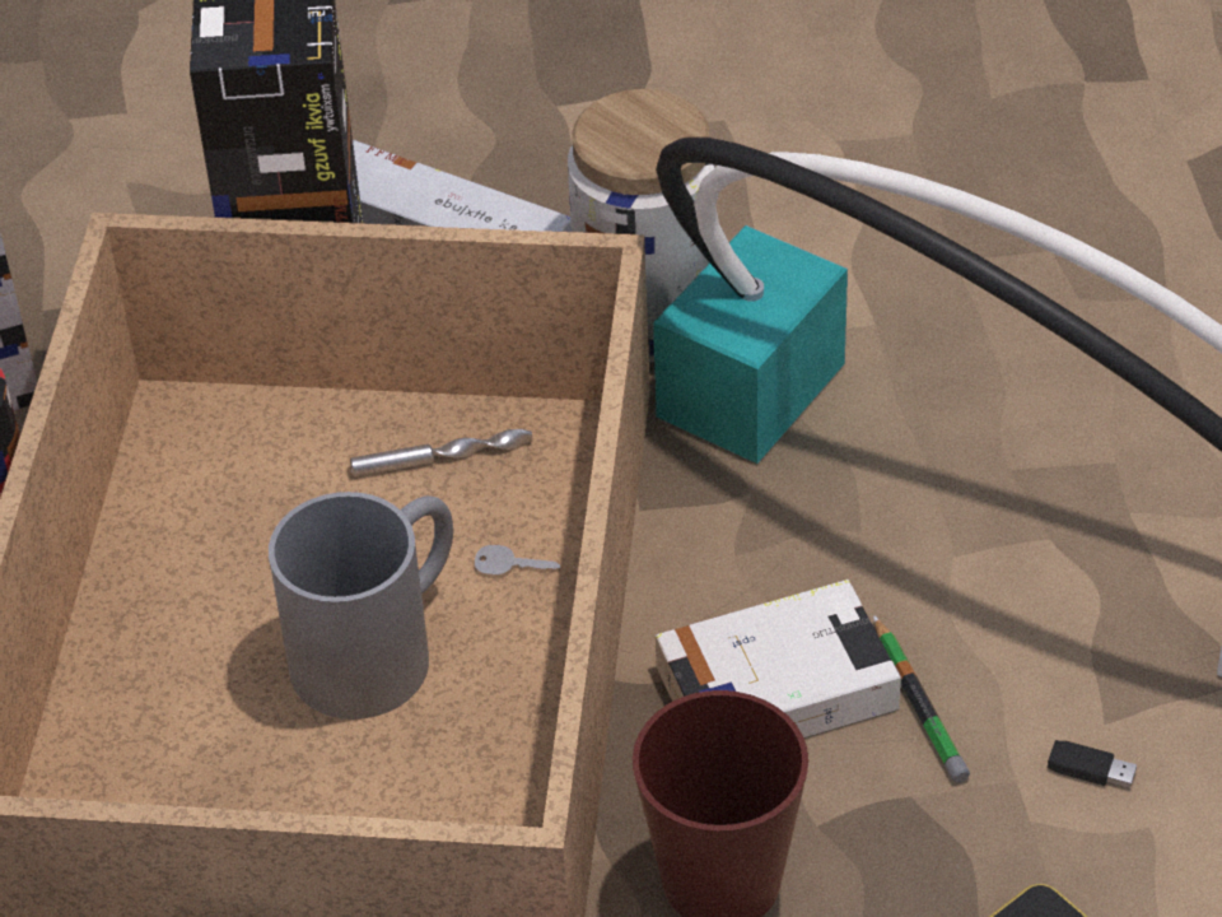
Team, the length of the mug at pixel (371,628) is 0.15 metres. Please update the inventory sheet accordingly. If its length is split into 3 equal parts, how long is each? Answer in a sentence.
It works out to 0.05 metres.

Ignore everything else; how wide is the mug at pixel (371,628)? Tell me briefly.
0.1 metres

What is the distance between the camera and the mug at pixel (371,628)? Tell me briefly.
1.92 metres.

